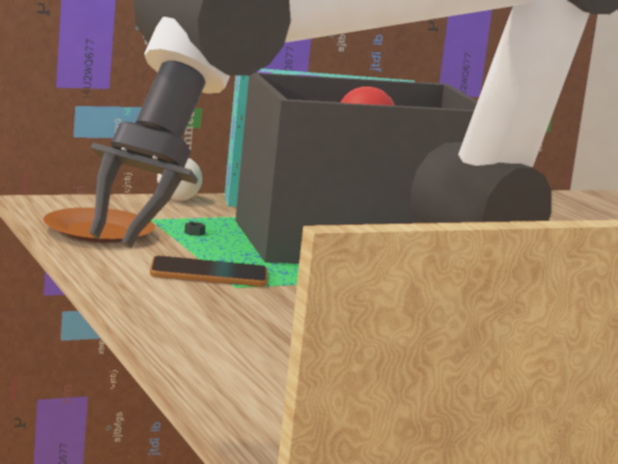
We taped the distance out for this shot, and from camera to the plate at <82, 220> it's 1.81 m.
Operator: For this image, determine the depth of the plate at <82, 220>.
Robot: 1.81 m
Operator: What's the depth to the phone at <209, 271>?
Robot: 1.66 m
